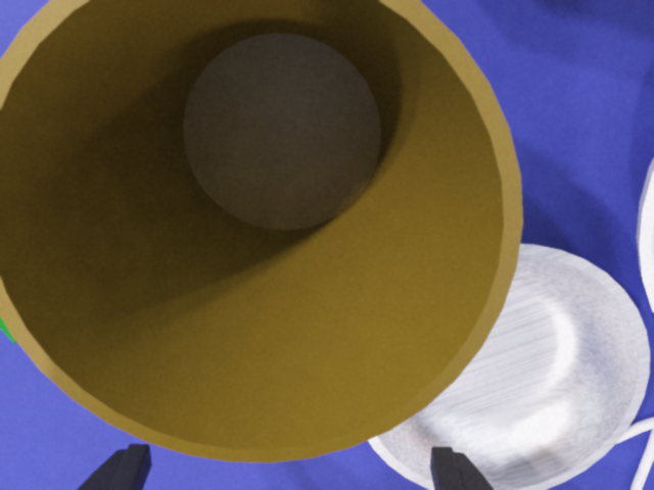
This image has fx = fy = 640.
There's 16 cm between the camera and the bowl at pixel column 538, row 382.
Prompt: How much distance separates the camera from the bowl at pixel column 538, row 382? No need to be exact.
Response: 16 cm

